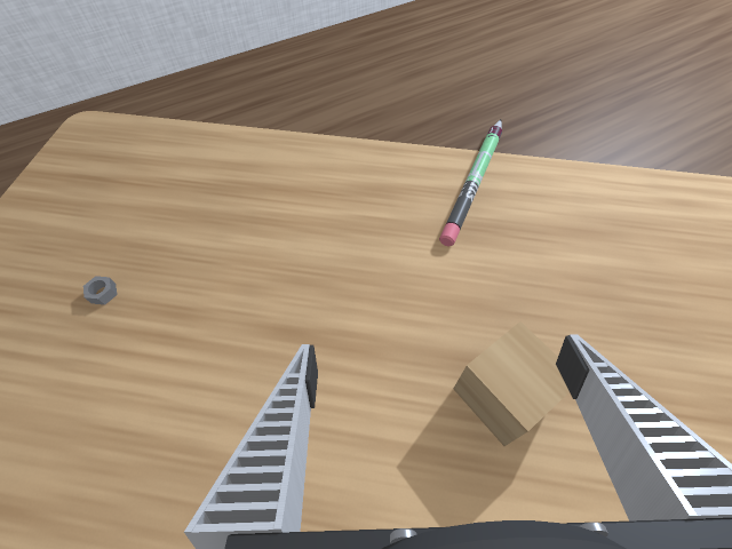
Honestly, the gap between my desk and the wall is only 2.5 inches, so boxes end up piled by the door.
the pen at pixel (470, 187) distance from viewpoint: 9.6 inches
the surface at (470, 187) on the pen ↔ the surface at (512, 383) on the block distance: 5 inches
